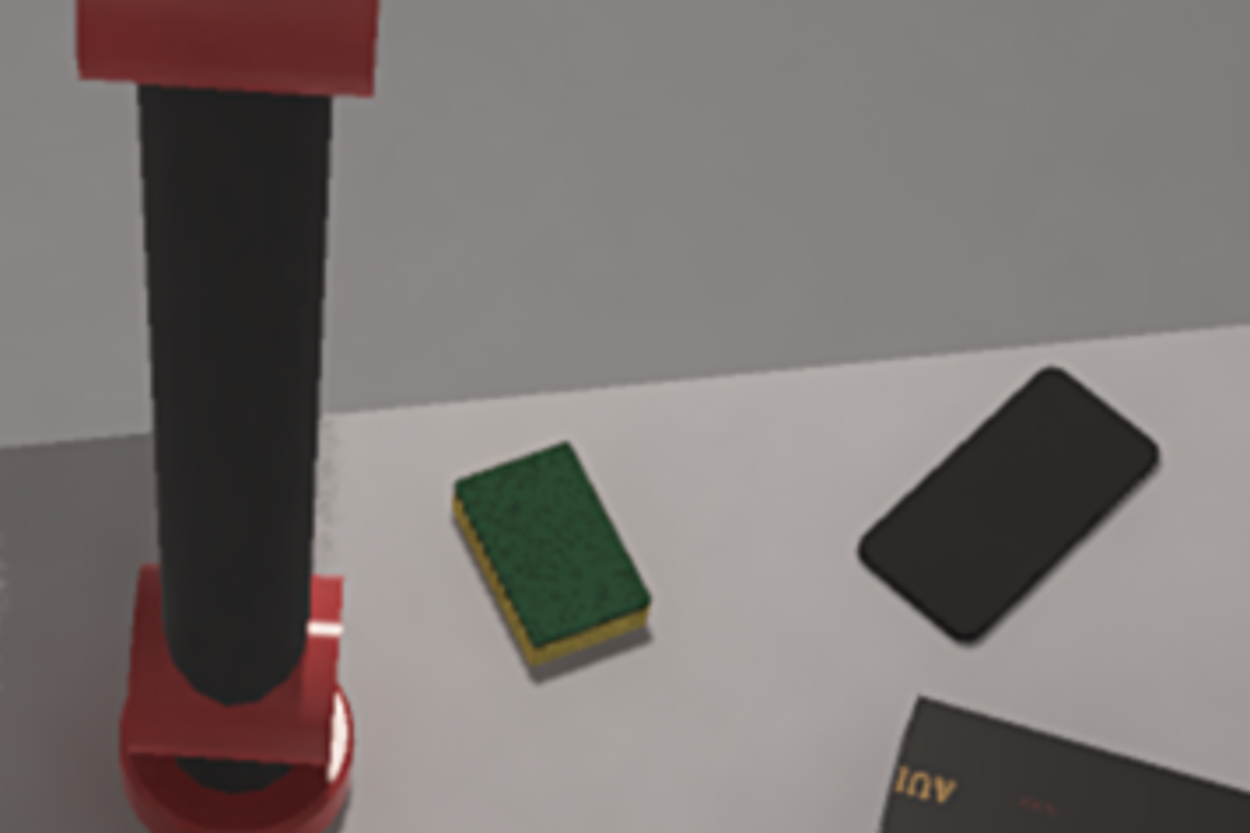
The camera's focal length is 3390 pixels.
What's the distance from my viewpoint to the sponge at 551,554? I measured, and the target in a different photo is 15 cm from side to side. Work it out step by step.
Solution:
Real size ≈ 6.8 cm
Opposite edges: (488, 583), (610, 522)
Size in pixels = √((610 - 488)² + (583 - 522)²) = 136 px
Depth = focal length · real size / size in pixels = 3390 · 6.8 / 136 = 169.5 cm
